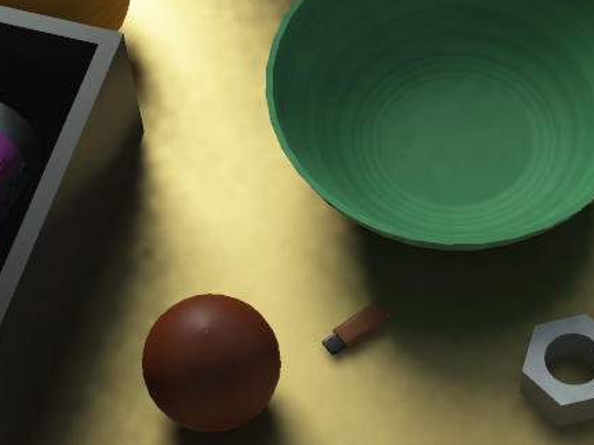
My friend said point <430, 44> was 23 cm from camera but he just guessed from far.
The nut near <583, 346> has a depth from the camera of 81.9 cm.
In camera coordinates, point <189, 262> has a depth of 86.2 cm.
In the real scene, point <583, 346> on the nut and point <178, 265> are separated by 18.1 cm, point to point.
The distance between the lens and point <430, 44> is 90.4 cm.
